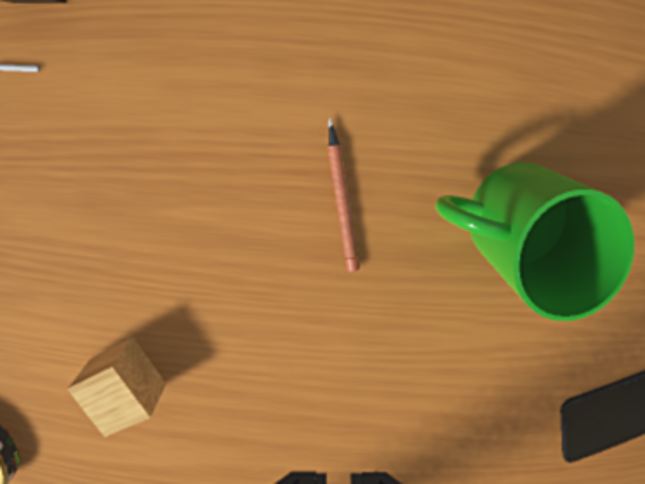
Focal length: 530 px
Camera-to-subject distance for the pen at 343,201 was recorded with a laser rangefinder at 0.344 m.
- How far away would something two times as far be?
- 0.688 m.
